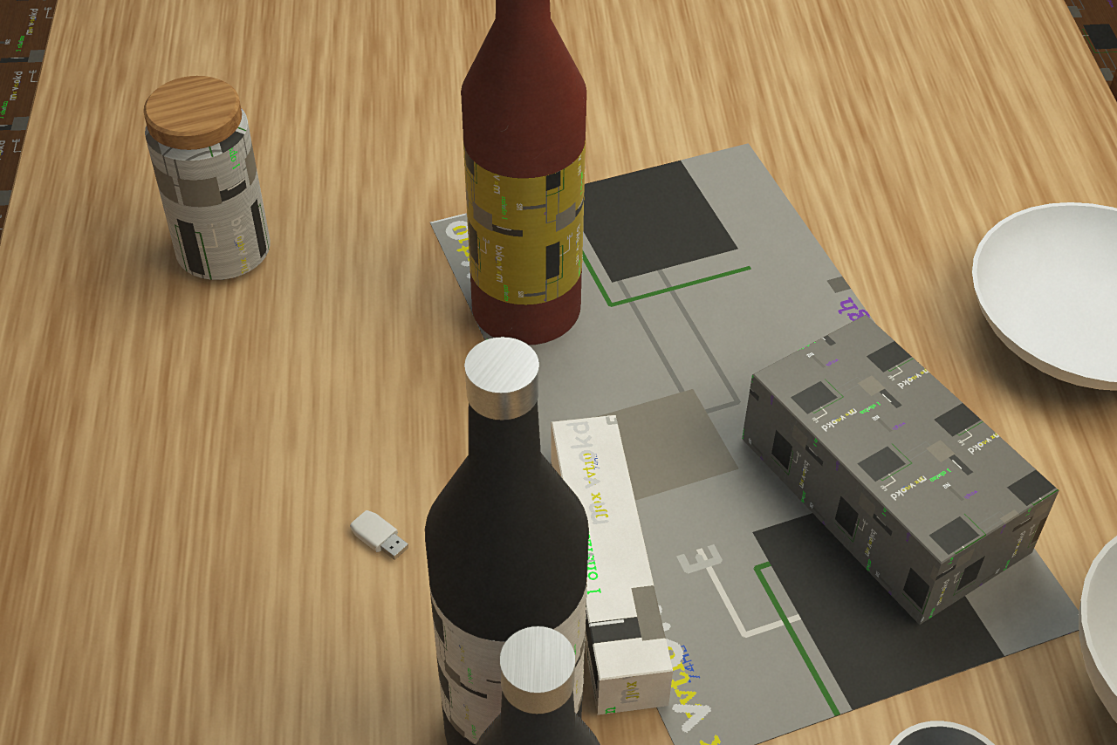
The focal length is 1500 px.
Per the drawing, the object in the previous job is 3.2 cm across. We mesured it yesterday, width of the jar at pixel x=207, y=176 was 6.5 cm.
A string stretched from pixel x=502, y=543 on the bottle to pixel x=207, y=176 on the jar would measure 43.4 cm.
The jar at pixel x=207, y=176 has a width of 6.5 cm.
